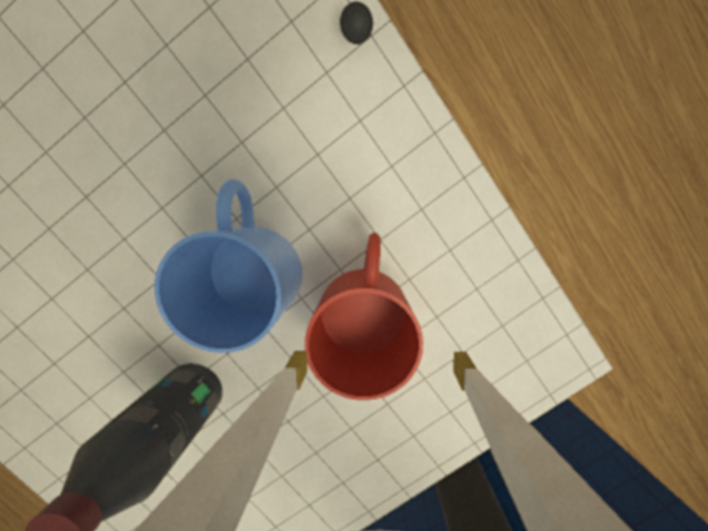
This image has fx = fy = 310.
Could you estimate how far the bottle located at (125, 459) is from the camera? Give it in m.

0.204m

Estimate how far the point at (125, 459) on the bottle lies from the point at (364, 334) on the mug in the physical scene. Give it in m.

0.191m

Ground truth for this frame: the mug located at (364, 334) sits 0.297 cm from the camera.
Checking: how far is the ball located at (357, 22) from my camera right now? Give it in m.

0.236m

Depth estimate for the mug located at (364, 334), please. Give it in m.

It looks closer to 0.297m, so I'd double-check that 0.297 cm.

